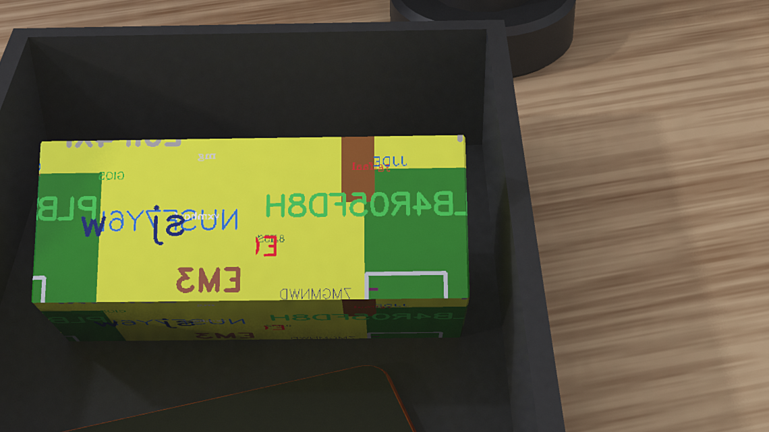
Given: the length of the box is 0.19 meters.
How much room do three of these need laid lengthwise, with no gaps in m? Going by the figure you gave, it's 0.57 meters.
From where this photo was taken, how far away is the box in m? Depth: 0.628 meters.
